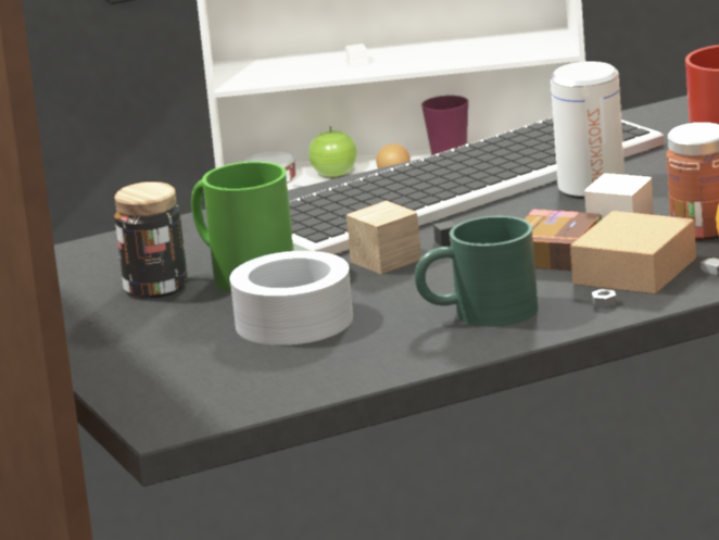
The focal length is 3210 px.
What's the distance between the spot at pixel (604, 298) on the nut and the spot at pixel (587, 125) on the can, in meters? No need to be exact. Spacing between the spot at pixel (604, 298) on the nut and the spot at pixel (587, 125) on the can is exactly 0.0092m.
About 0.3m, going by the photo. Is 0.0092m a typo?
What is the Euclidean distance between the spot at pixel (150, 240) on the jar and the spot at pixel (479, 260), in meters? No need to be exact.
0.3m
